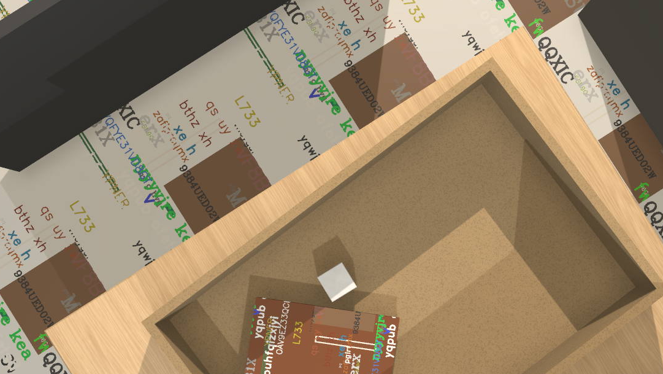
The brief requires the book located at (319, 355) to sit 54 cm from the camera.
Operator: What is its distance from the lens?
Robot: 302 cm
